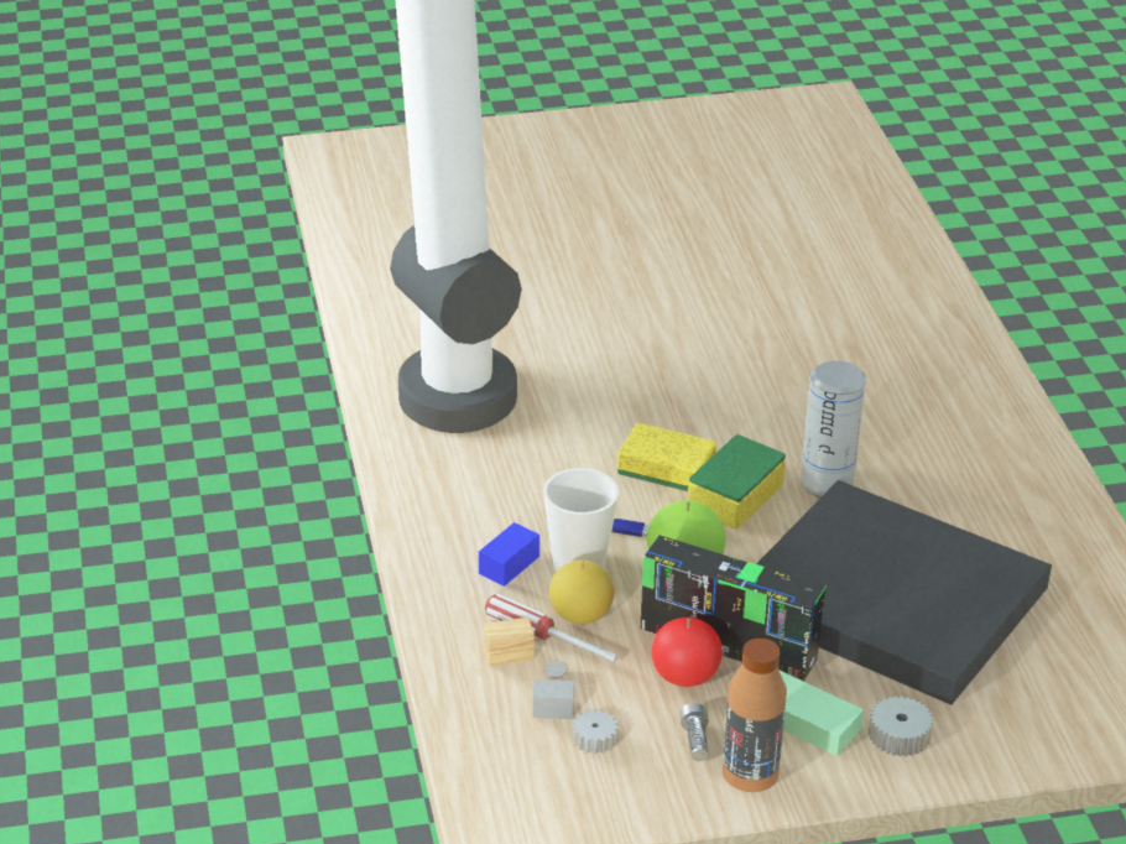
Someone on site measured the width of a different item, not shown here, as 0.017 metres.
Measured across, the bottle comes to 0.05 metres.
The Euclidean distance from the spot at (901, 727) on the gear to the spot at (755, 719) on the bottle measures 0.16 metres.
